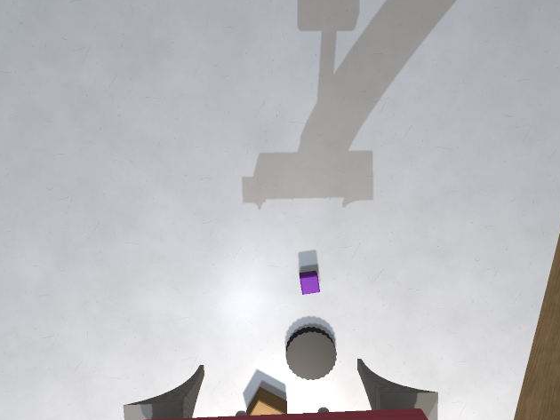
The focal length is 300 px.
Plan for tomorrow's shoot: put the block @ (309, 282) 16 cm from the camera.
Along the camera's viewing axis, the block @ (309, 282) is 34.3 cm out.
